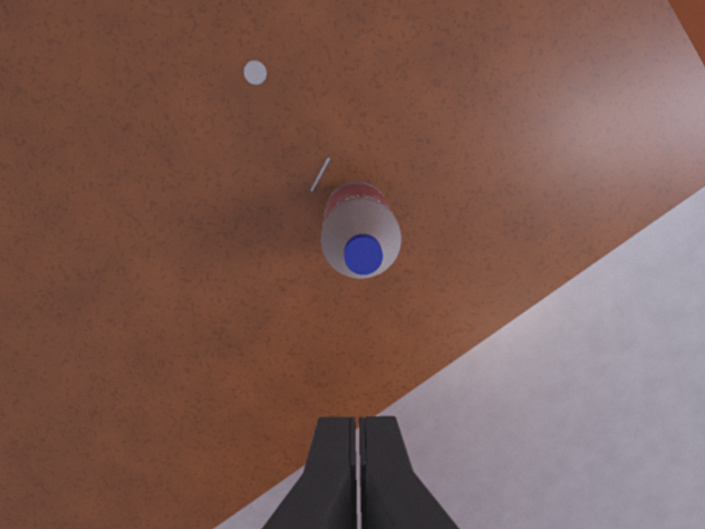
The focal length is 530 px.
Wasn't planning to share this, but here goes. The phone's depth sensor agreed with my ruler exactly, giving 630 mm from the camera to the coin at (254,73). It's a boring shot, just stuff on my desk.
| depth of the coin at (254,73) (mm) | 630 |
